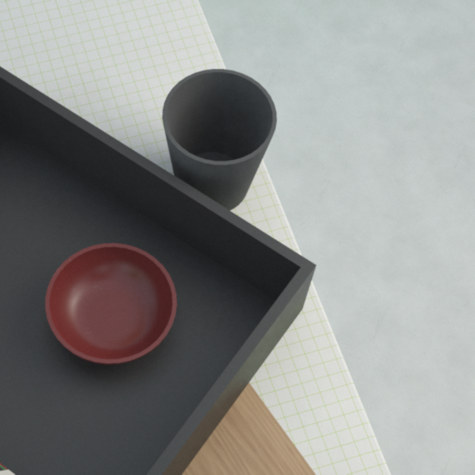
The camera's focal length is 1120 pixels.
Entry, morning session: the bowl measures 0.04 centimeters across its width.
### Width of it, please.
About 9.4 centimeters, going by the photo. Is 0.04 centimeters a typo?

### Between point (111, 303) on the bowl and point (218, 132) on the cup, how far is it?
about 16.2 centimeters

